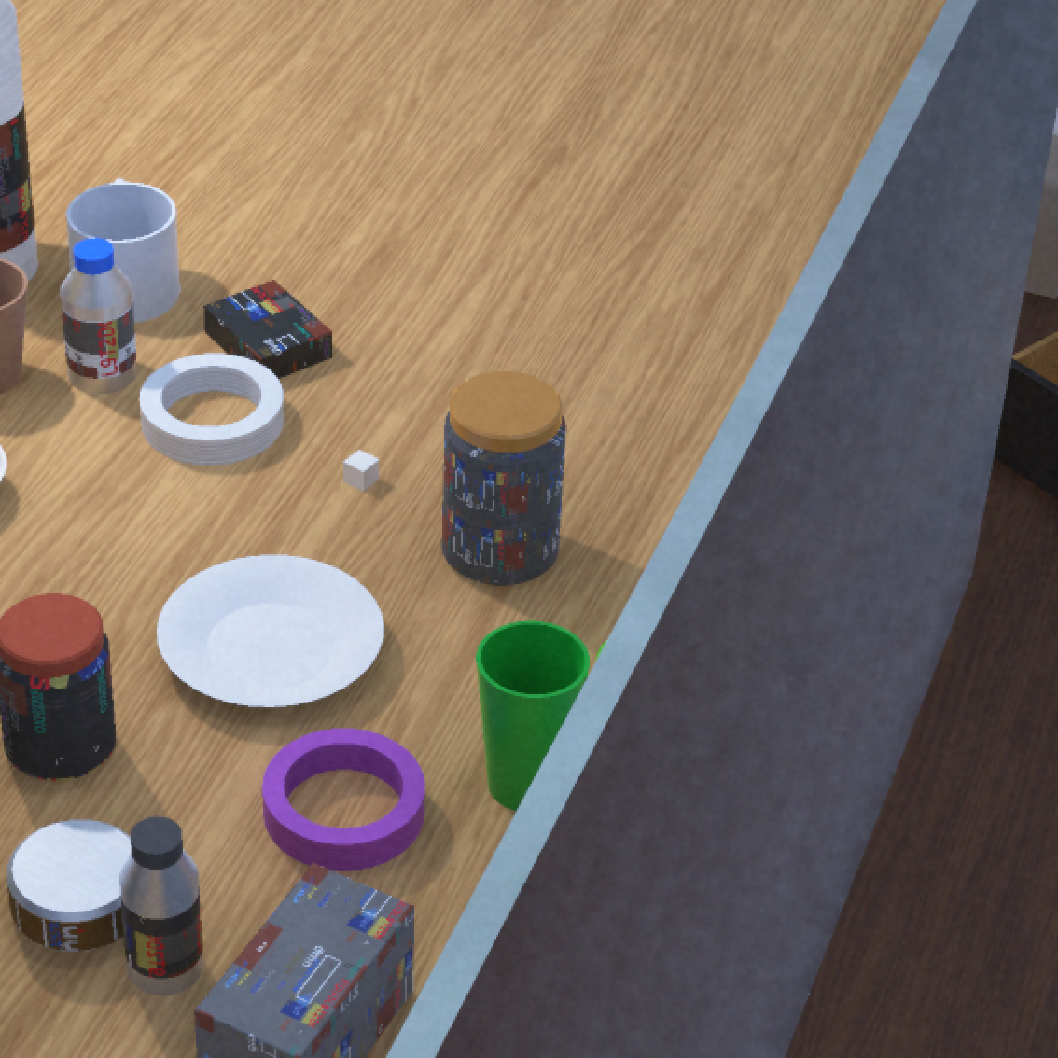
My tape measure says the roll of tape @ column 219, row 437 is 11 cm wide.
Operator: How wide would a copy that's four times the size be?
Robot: 44 cm
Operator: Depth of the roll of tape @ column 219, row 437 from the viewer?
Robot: 211 cm
